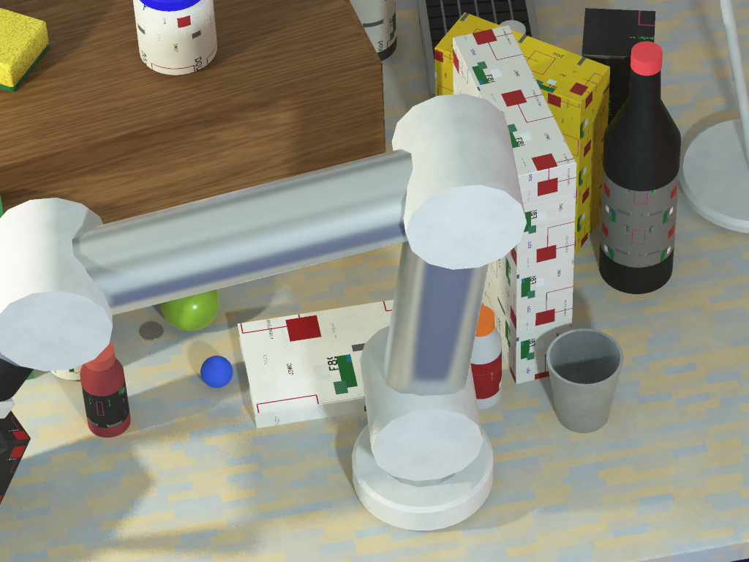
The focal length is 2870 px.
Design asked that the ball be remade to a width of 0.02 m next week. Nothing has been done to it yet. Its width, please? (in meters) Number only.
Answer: 0.03
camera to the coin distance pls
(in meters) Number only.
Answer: 2.92
